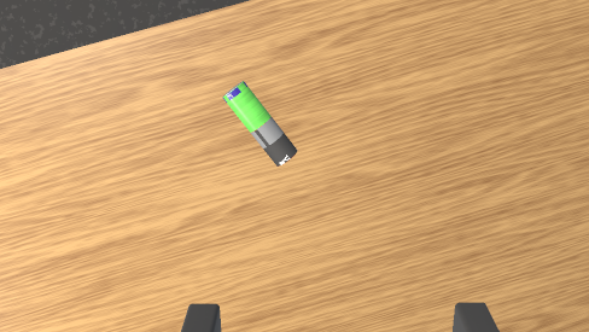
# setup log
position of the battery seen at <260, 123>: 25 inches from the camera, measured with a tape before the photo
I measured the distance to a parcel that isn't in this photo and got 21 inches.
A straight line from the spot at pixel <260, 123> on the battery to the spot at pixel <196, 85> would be 3 inches long.
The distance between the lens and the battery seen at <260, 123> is 25 inches.
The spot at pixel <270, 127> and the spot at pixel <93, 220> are 9 inches apart.
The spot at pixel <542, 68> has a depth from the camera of 27 inches.
